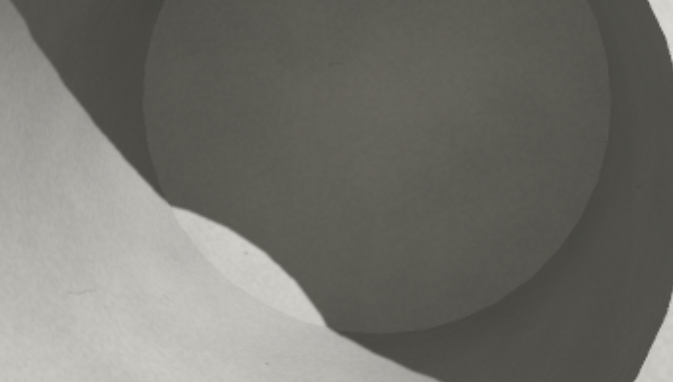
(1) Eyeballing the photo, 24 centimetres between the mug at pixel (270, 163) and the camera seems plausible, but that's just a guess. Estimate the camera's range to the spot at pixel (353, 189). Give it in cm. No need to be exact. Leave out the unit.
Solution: 17
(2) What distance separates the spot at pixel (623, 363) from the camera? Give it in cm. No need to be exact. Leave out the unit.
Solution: 10
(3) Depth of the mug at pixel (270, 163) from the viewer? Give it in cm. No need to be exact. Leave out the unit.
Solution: 17
